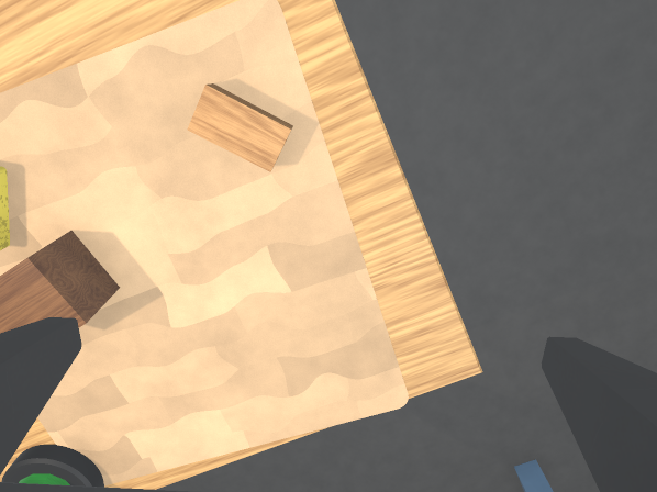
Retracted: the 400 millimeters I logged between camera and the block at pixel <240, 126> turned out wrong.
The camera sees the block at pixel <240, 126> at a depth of 320 millimeters.
